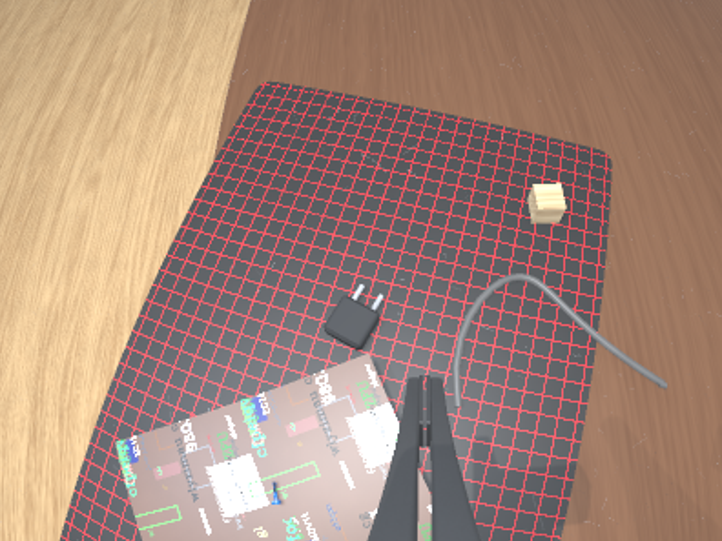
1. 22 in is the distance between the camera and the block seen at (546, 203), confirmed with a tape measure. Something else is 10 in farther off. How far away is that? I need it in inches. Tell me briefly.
It works out to 32 in.
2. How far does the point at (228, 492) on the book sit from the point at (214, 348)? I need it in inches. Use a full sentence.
In the real scene, the point at (228, 492) on the book and the point at (214, 348) are separated by 6.6 in, point to point.
